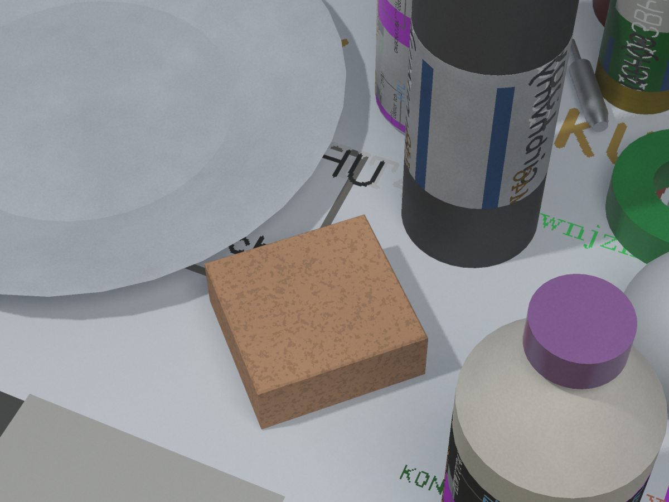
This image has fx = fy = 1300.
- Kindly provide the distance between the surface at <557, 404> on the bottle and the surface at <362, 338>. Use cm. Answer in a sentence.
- As the crow flies, the surface at <557, 404> on the bottle to the surface at <362, 338> is 14.4 cm.
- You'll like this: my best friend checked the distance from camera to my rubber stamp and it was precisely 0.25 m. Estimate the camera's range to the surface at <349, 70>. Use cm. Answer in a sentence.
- The distance between the lens and the surface at <349, 70> is 62.7 cm.
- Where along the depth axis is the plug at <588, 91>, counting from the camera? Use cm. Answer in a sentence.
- The depth of the plug at <588, 91> is 60.2 cm.
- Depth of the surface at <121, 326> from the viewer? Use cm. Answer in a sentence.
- The camera is separated from the surface at <121, 326> by 53.8 cm.
